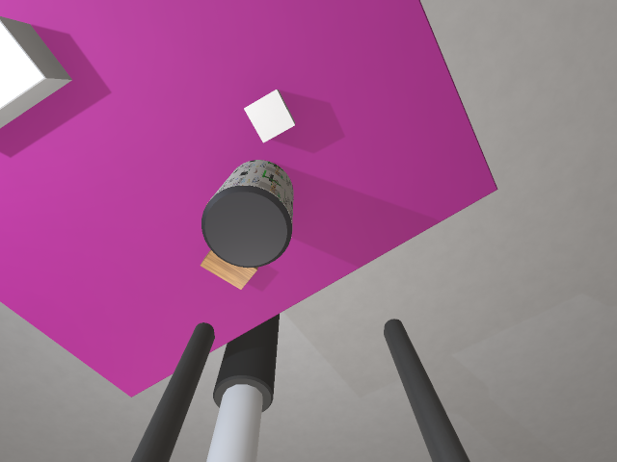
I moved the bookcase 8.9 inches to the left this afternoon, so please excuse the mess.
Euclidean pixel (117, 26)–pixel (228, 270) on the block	10.4 inches.
